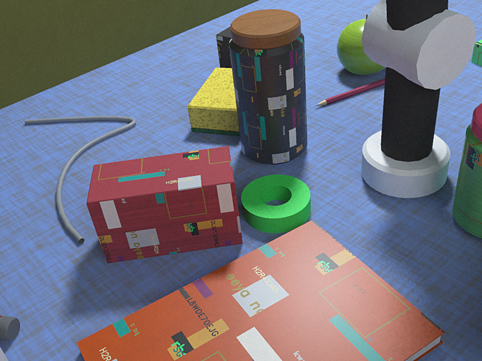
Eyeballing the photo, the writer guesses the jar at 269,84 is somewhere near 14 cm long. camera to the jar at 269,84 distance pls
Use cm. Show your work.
Physical size ≈ 16.3 cm
Endpoints: (264, 9), (273, 164)
Apparent size = √((273 - 264)² + (164 - 9)²) = 155 px
Focal length ≈ 550 px
Distance from the camera = focal length × physical size / apparent size = 550 × 16.3 / 155 = 57.8 cm
